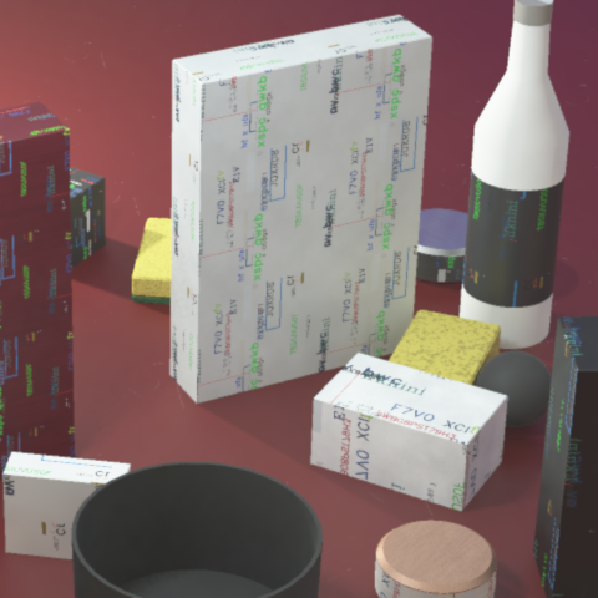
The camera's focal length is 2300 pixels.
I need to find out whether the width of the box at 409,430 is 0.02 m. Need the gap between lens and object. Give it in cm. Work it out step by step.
True span ≈ 9.6 cm
Edges: (390, 489), (424, 373)
Span in the image = √((424 − 390)² + (489 − 373)²) = 121 px
Distance = focal length × true span ÷ span in the image = 2300 × 9.6 ÷ 121 = 182.5 cm
